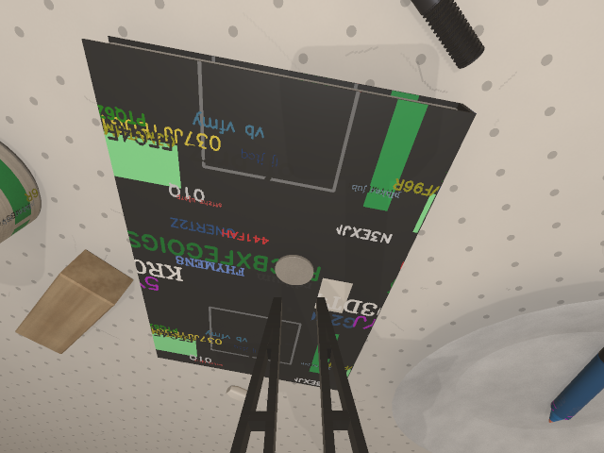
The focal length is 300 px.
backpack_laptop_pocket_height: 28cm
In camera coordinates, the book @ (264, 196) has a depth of 14cm.
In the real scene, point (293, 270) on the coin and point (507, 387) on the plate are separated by 20cm, point to point.
